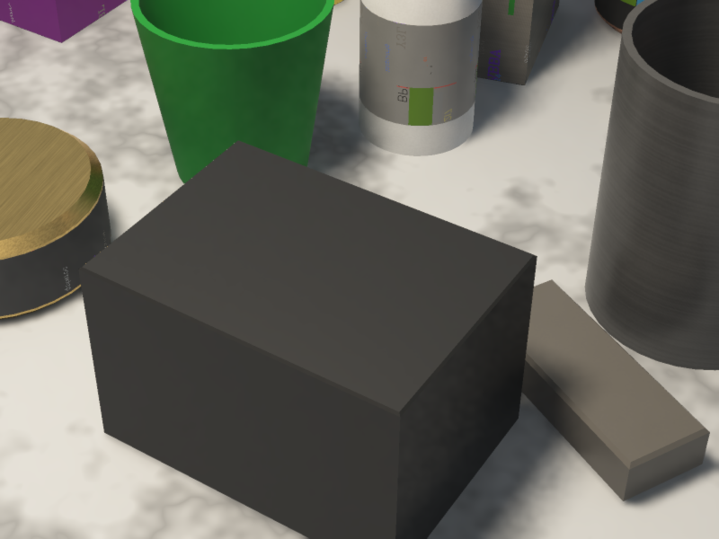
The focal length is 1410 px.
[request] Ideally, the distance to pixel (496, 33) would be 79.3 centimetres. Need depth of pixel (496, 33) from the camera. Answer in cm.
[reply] 60.7 centimetres.
